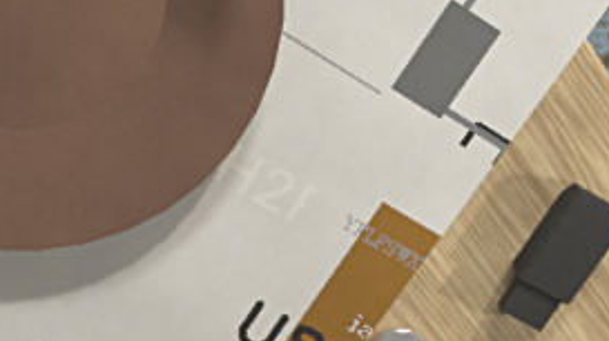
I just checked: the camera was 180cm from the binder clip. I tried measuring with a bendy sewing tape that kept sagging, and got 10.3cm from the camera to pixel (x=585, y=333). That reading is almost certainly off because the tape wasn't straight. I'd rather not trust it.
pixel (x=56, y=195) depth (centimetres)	39.9
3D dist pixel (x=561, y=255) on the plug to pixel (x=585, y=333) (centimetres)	4.9
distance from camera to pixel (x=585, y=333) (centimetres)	43.6
